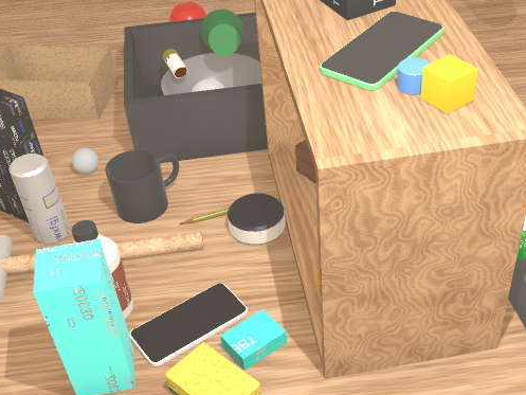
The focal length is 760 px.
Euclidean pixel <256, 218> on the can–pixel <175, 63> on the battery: 15.1 in.
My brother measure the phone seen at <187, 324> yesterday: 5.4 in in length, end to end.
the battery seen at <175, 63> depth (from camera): 48.5 in.
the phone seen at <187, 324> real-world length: 5.4 in.
